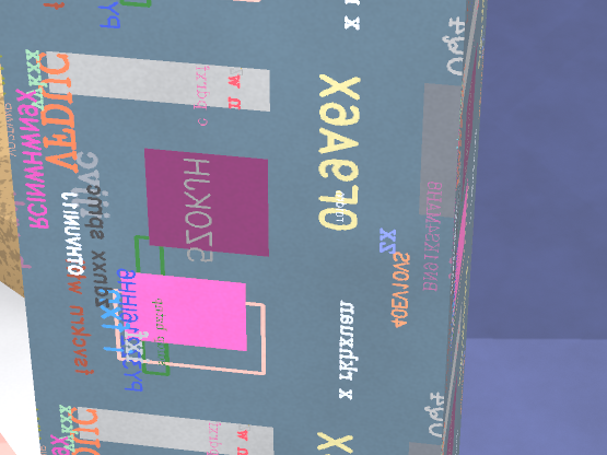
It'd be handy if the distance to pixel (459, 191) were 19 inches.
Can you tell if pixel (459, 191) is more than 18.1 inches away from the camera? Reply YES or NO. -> NO
